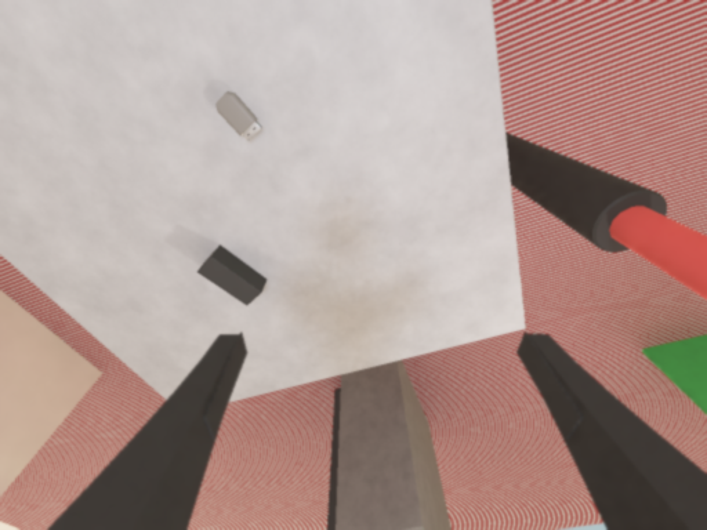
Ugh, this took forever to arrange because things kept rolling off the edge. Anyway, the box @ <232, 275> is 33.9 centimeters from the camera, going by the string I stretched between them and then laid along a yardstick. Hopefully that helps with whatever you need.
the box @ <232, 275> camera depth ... 33.9 centimeters.
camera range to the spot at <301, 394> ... 162.5 centimeters.
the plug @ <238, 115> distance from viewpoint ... 27 centimeters.
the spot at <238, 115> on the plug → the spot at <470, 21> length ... 20.5 centimeters.
